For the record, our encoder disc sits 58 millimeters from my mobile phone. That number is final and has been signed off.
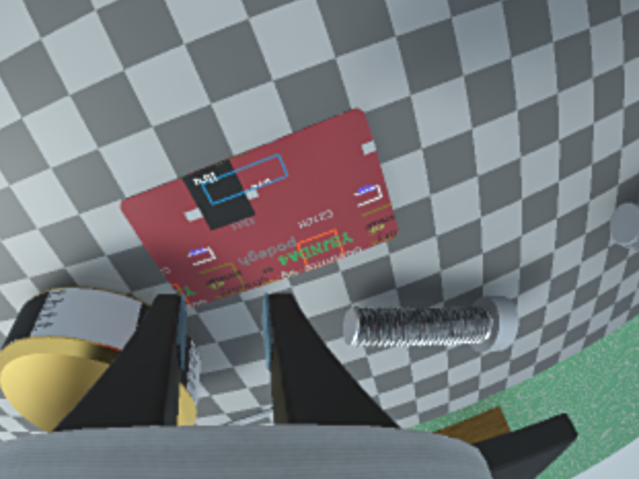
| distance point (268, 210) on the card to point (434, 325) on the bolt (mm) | 83 |
